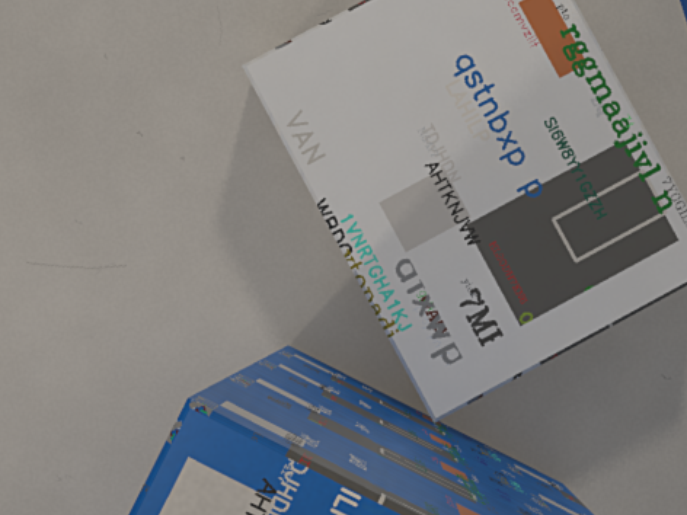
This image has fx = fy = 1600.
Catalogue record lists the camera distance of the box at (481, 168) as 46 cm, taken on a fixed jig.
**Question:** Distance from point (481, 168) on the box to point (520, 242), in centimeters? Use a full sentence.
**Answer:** The segment joining point (481, 168) on the box and point (520, 242) has a length of 2.4 cm.

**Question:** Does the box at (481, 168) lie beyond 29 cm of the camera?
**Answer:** Yes

